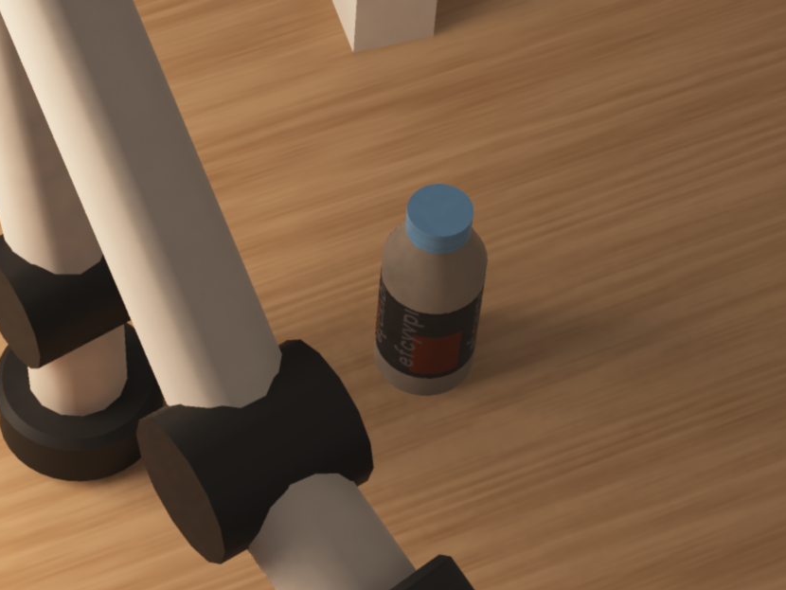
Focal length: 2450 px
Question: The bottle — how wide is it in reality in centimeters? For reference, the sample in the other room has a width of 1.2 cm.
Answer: 4.7 cm.

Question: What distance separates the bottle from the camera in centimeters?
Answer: 111.6 cm.

